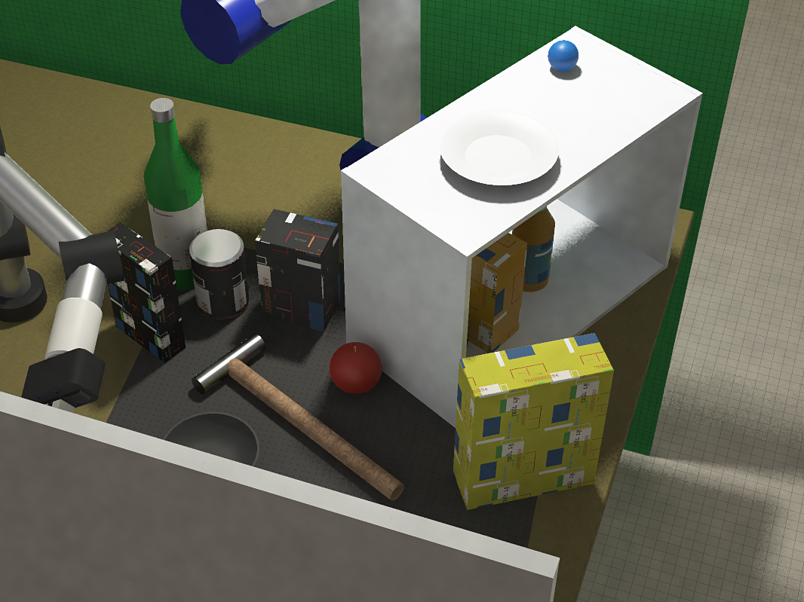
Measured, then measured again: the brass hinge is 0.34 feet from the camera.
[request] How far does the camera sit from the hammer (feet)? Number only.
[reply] 5.8
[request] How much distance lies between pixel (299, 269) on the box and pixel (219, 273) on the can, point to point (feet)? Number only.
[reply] 0.4
